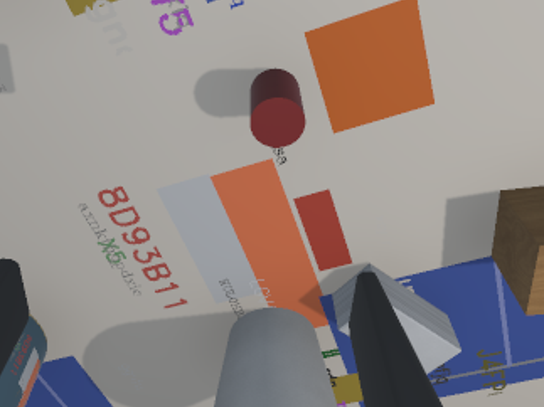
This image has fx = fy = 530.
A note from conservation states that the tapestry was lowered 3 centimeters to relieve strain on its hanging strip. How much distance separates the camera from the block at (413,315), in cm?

~28 centimeters

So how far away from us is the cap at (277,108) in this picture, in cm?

~20 centimeters

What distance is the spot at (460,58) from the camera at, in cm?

~22 centimeters

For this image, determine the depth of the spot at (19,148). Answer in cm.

~24 centimeters

